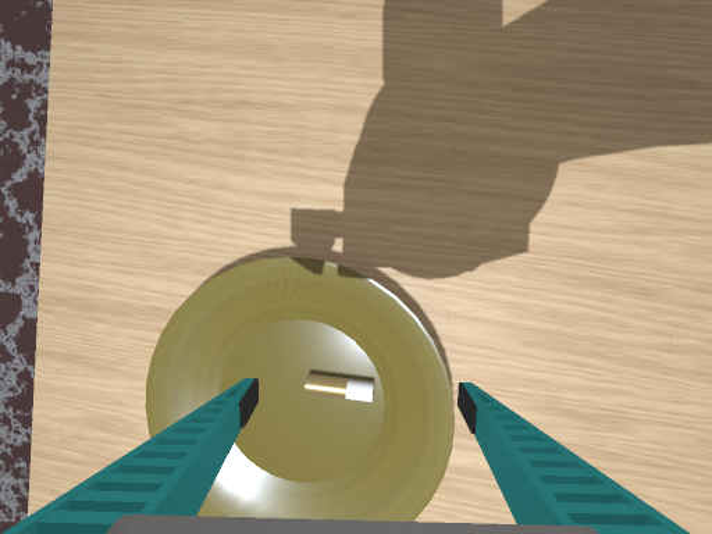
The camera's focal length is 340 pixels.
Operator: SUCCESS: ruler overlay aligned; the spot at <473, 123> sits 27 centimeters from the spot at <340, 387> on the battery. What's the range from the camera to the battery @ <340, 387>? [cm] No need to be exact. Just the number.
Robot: 32
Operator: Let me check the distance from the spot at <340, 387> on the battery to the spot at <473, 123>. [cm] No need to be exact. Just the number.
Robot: 27
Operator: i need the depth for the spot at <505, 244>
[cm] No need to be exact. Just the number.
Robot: 32
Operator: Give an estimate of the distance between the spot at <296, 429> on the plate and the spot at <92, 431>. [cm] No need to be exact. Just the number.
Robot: 23
